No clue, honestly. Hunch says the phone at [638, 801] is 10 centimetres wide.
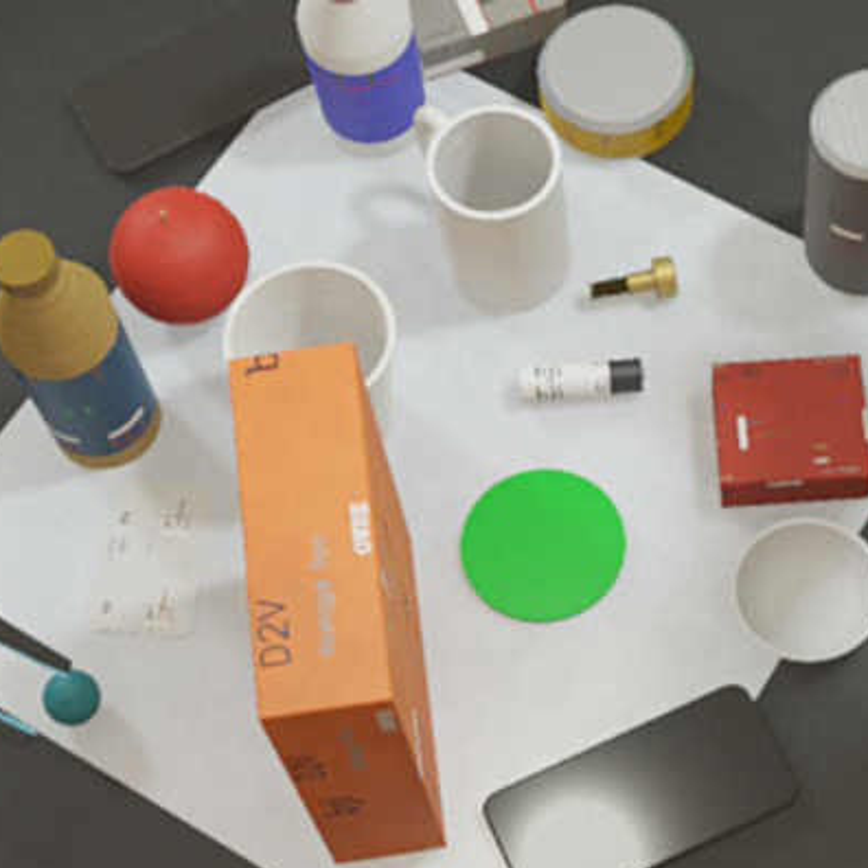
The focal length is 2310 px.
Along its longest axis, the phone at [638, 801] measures 14.3 centimetres.
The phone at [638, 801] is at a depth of 112.5 centimetres.
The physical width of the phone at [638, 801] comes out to 7 centimetres.
